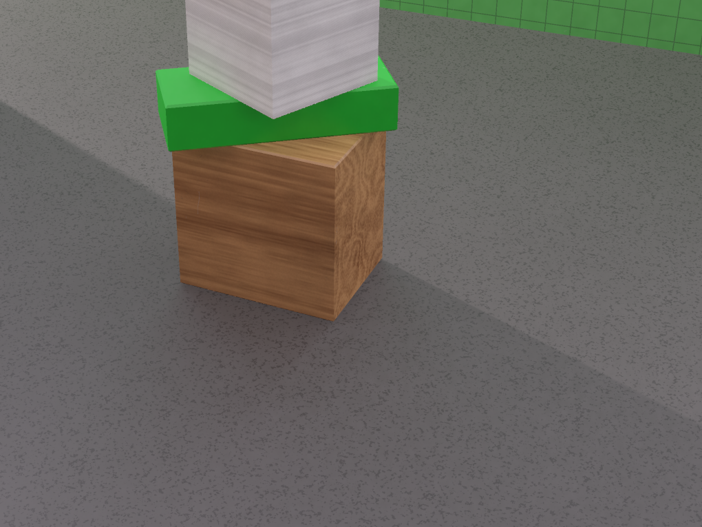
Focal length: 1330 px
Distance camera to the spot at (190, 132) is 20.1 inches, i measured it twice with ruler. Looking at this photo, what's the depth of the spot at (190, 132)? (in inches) 20.1
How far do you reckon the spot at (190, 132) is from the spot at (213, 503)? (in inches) 5.7
